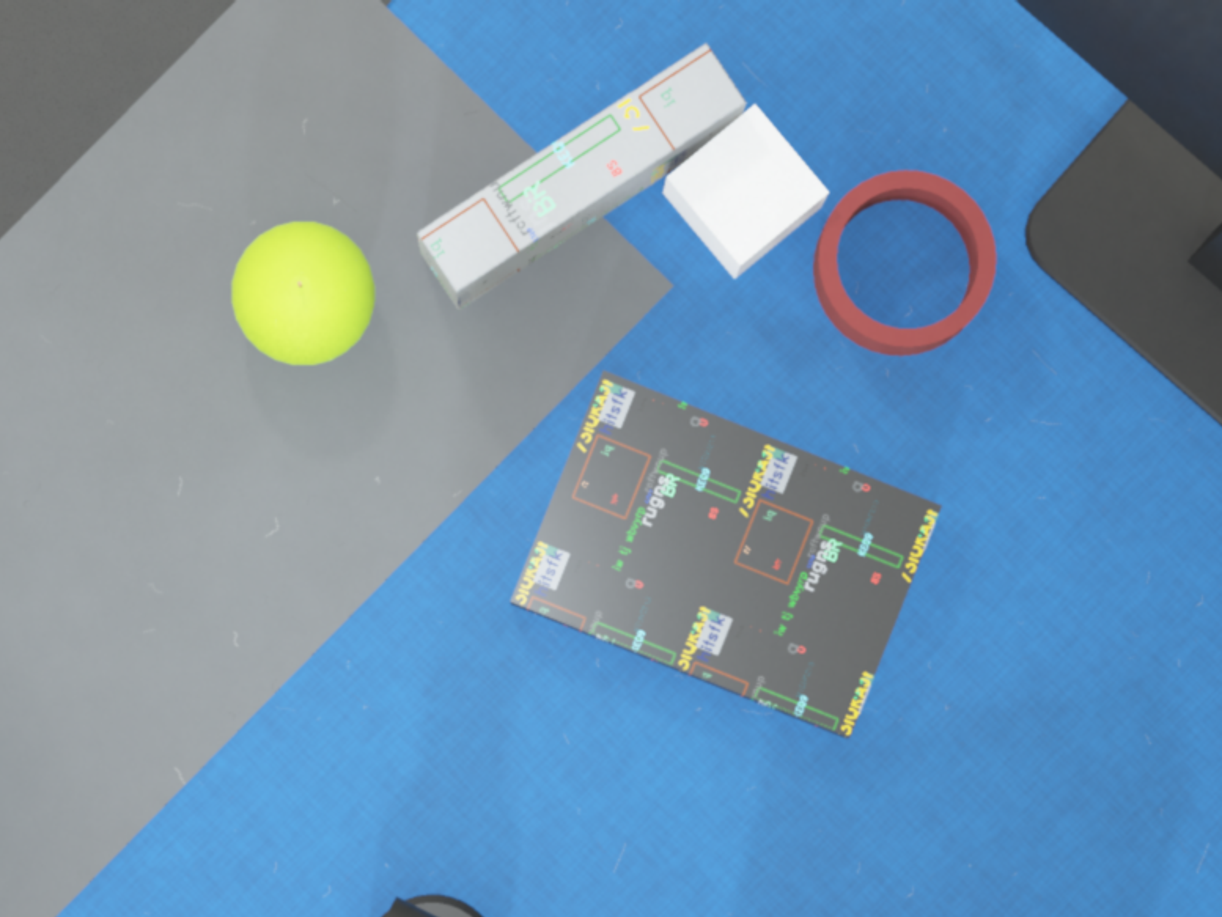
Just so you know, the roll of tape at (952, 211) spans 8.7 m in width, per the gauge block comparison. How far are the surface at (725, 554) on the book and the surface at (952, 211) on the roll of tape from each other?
Approx. 0.22 m

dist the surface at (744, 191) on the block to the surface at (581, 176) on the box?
Approx. 0.09 m

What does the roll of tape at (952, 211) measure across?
I think there's been a mix-up: it looks like 0.1 m, not 8.7 m.

